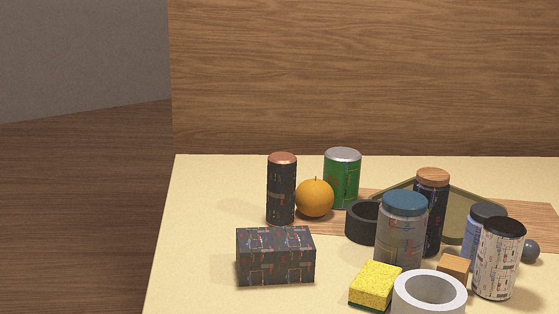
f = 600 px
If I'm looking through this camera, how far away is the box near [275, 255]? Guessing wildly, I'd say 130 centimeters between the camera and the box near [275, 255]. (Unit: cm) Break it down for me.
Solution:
True span ≈ 12.2 cm
Edges: (236, 257), (315, 254)
Apparent span = sqrt((315 - 236)^2 + (257 - 254)^2) = 79 px
Distance from the camera = focal length * true span / apparent span = 600 * 12.2 / 79 = 92.7 cm
